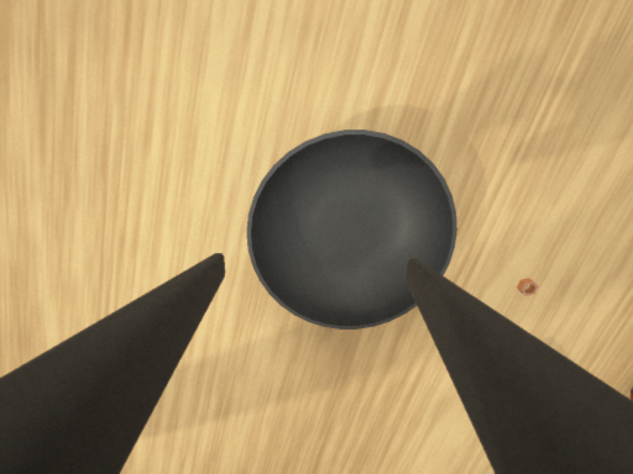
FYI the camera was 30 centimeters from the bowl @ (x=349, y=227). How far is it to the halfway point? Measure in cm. 15 centimeters
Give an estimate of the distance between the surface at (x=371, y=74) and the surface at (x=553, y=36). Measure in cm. 14.7 centimeters
